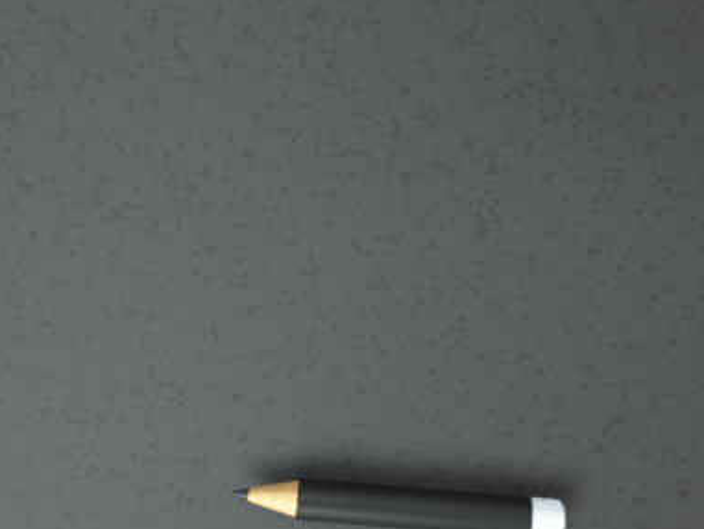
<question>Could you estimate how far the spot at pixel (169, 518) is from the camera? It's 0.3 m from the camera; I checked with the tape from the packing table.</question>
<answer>0.3 m from the camera.</answer>
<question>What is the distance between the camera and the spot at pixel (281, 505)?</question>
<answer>The depth is 0.287 m.</answer>
